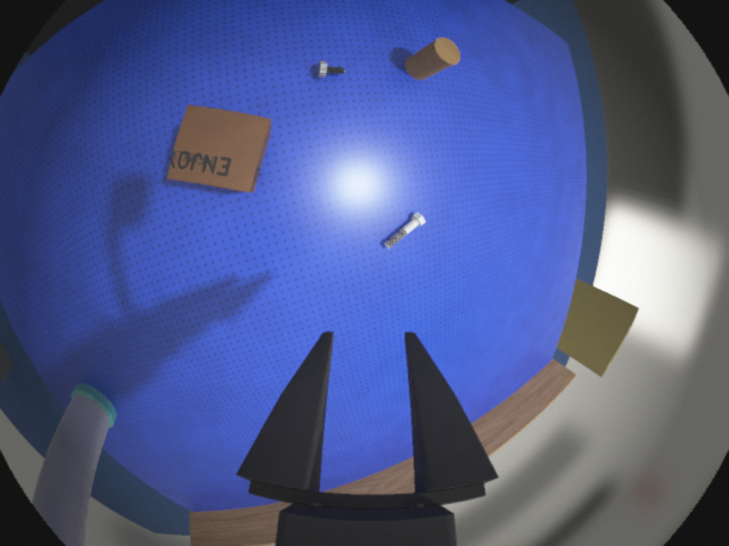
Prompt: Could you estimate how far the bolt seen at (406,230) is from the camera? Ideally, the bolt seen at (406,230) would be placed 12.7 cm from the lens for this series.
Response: 29 cm

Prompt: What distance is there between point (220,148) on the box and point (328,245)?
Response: 15.6 cm

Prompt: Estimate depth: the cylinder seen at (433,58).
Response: 18.9 cm

